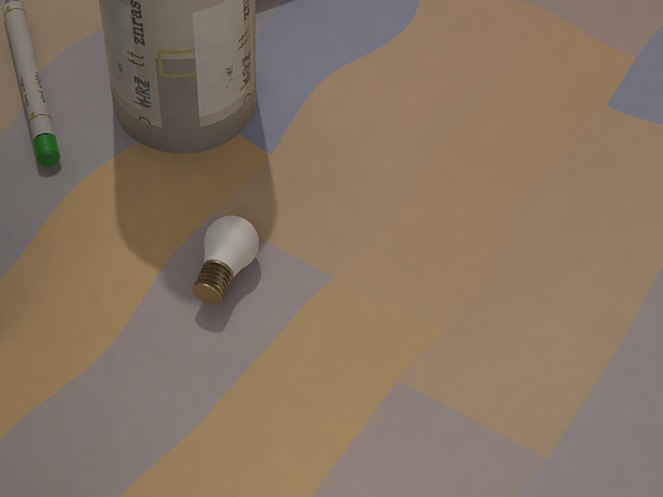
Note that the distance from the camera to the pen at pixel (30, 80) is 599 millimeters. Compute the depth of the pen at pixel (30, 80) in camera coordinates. 599 millimeters.
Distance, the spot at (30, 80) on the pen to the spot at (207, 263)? 121 millimeters.
